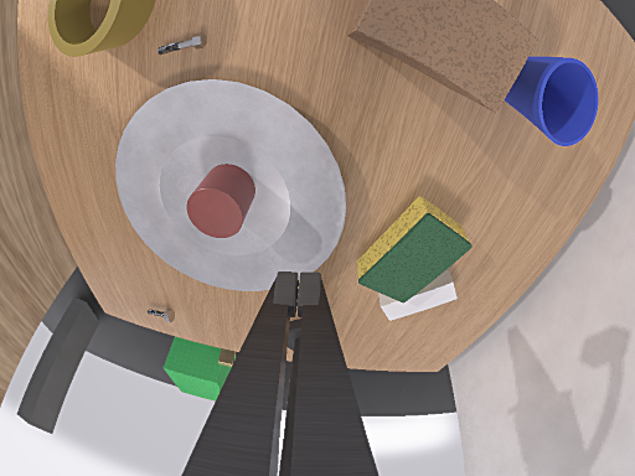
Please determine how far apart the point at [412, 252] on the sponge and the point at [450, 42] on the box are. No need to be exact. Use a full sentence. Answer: The straight-line distance between the point at [412, 252] on the sponge and the point at [450, 42] on the box is 20 cm.
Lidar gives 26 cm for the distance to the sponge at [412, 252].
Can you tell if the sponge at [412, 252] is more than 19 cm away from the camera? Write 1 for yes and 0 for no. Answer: 1
